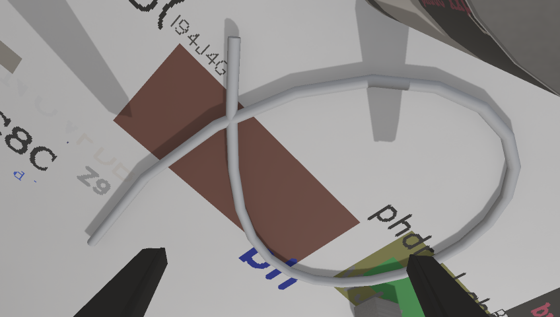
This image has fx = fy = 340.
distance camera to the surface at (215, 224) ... 182 mm
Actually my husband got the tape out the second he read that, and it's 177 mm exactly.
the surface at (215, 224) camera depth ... 177 mm
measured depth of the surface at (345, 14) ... 126 mm
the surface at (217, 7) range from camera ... 129 mm
